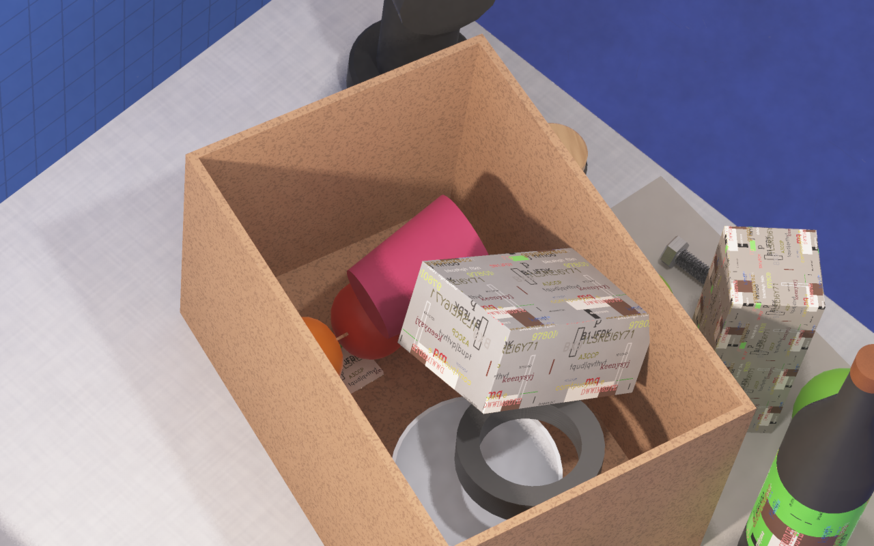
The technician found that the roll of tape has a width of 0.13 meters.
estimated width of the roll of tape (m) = 0.13
